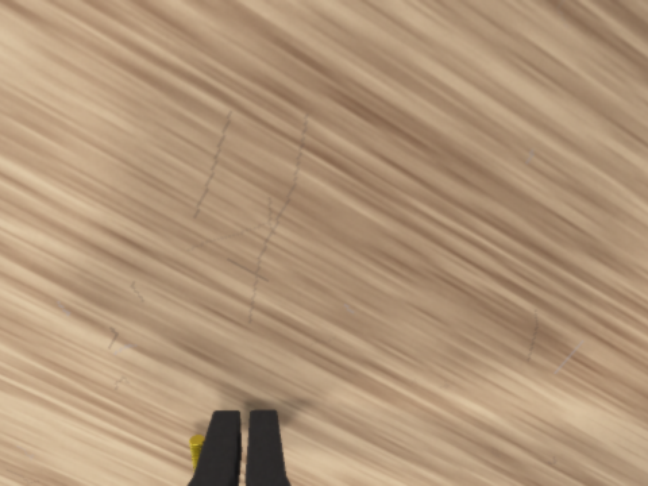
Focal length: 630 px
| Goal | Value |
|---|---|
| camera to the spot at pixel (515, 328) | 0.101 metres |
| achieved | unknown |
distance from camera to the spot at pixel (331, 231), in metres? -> 0.14
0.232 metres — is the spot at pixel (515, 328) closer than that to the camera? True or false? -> true
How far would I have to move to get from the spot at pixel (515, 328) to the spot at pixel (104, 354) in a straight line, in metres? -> 0.098
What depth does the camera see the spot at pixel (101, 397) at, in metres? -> 0.15
